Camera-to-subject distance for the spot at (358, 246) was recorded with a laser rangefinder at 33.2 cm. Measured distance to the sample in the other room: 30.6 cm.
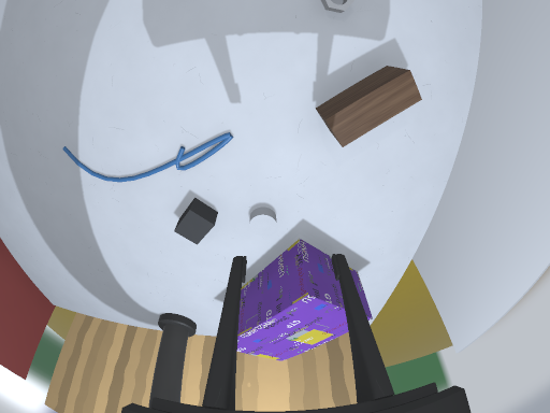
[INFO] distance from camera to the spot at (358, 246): 33.2 cm.
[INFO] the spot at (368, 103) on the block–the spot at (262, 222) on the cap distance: 17.3 cm.
